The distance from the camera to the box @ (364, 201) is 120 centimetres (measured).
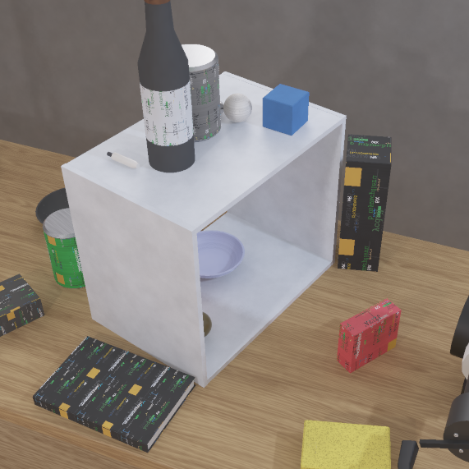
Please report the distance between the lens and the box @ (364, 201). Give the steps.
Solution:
Depth ≈ 120.0 cm (as stated)
No estimate is needed, so the answer is 120.0 cm.
